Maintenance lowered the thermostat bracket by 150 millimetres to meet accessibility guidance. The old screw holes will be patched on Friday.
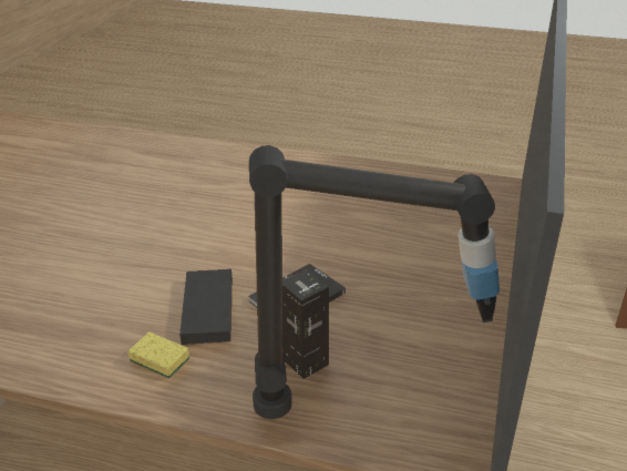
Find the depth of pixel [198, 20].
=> 5572 millimetres.
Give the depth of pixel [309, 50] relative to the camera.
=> 5035 millimetres.
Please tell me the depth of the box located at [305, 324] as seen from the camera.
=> 1353 millimetres.
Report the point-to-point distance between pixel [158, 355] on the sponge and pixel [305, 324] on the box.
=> 316 millimetres.
